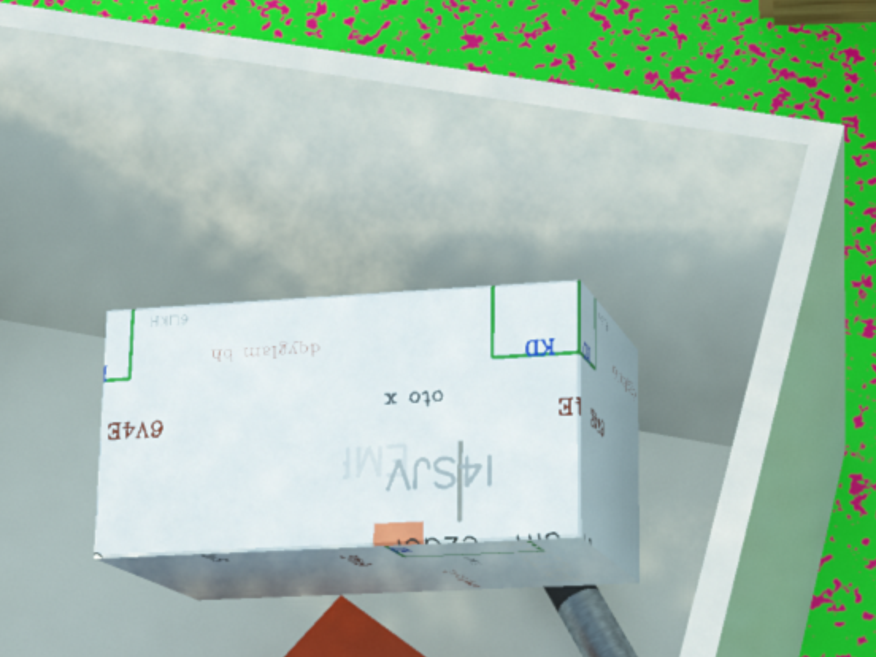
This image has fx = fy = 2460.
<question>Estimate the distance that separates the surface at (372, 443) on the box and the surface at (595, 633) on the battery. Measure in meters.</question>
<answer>0.13 metres</answer>
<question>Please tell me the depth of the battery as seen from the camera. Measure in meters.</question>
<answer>0.74 metres</answer>
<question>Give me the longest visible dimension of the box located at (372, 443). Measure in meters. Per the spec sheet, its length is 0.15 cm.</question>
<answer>That 0.15 cm doesn't fit this picture. I'd estimate 0.15 metres.</answer>
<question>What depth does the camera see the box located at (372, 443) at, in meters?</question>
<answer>0.64 metres</answer>
